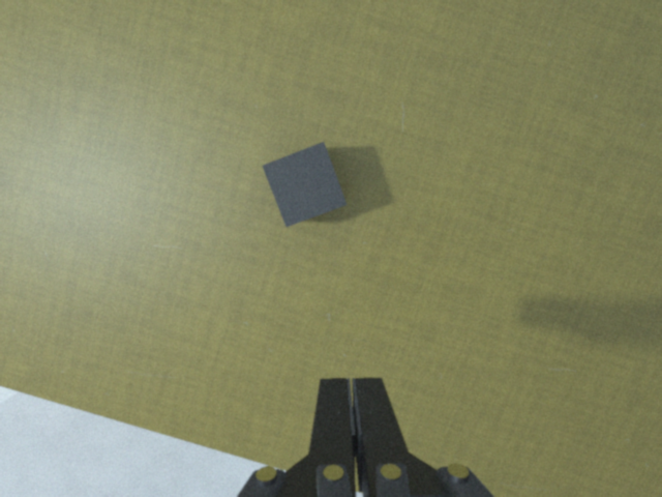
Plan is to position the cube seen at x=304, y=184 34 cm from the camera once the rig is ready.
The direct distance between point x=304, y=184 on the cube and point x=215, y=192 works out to 7.4 cm.
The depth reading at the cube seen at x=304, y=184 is 22.2 cm.
